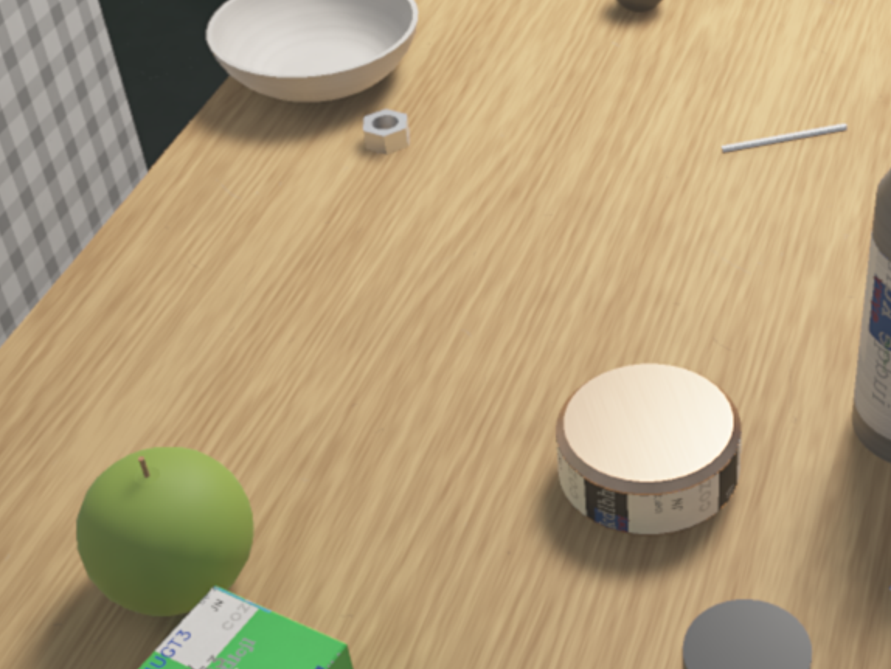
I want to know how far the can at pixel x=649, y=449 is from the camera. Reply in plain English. Estimated at 677 mm.
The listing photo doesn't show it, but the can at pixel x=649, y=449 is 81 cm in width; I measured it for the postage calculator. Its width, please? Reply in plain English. Roughly 81 mm. The 81 cm figure must have the wrong number or unit.
